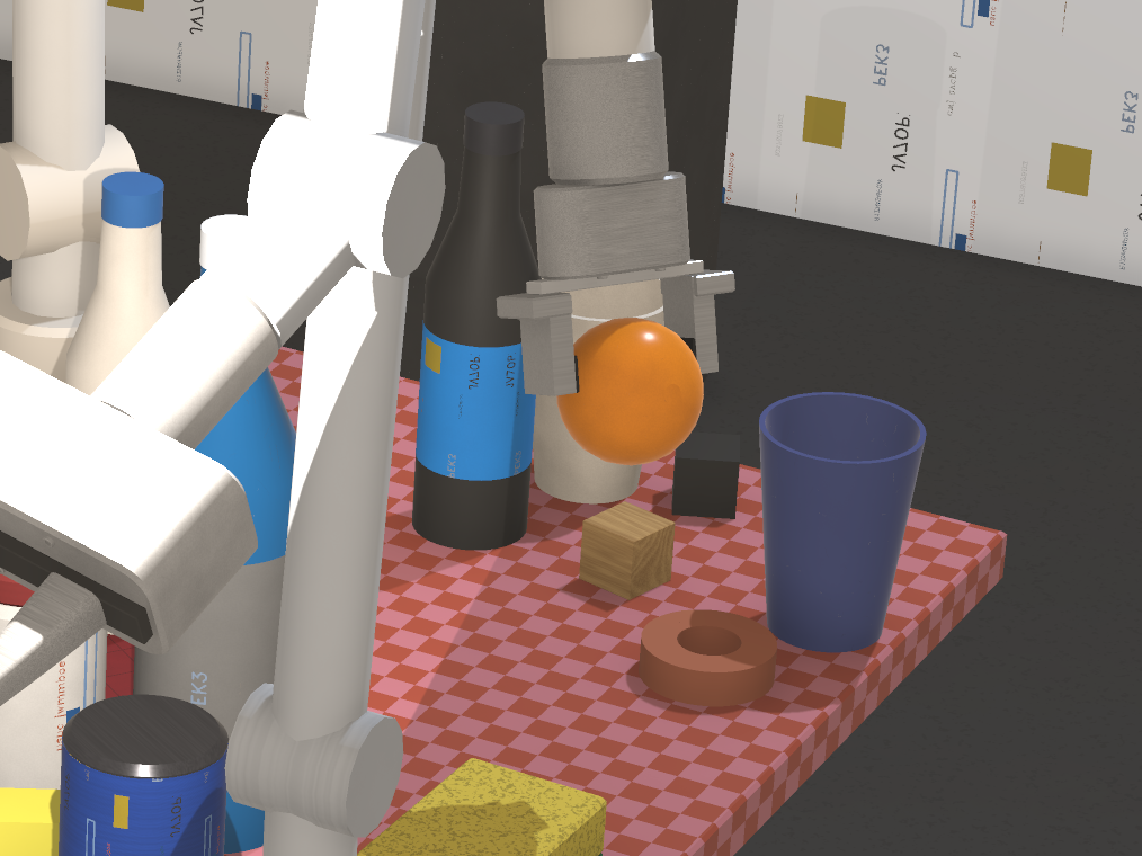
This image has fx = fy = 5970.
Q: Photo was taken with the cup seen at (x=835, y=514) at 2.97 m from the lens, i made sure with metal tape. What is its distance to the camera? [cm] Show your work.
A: Distance ~ 297.0 cm, as given
No estimate is needed, so the answer is 297.0 cm.
